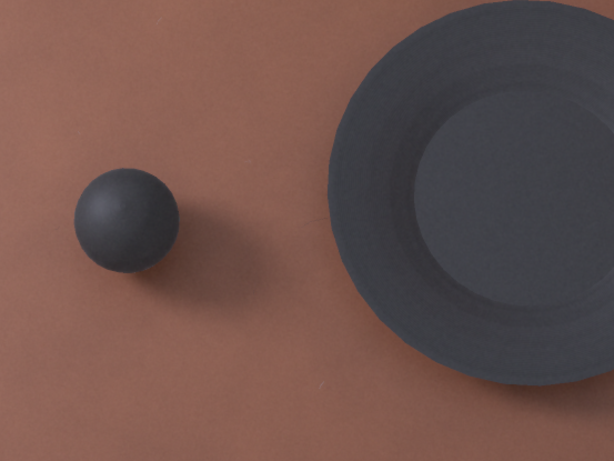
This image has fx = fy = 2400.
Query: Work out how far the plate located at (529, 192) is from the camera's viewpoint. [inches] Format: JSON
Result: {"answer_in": 39.3}
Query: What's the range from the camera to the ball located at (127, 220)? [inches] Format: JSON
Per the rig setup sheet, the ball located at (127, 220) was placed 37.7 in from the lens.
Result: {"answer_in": 37.7}
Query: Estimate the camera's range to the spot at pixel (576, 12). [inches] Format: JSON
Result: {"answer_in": 39.6}
